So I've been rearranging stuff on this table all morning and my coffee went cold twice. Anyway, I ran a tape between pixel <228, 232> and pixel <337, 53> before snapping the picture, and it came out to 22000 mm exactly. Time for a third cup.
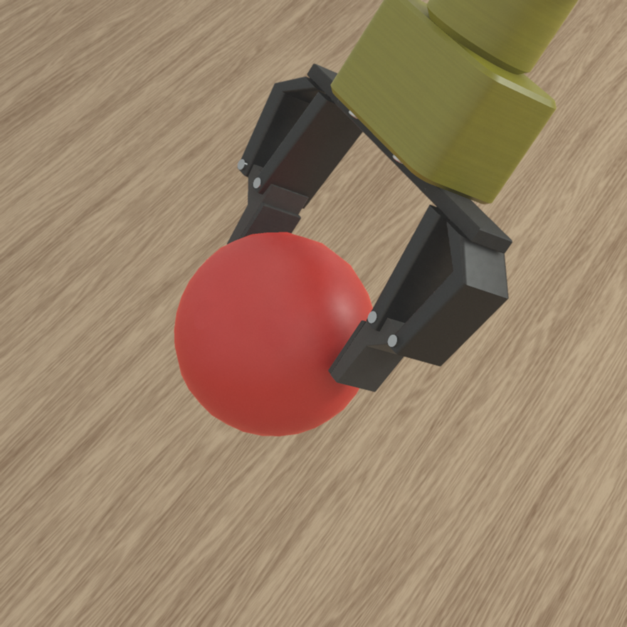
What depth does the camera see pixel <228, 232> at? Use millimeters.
Approx. 1330 mm.
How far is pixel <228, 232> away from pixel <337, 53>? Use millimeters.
22000 mm can't be right. It looks like about 339 mm.
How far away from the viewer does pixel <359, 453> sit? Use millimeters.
Approx. 1099 mm.
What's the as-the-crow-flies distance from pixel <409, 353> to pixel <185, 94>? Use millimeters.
Approx. 981 mm.
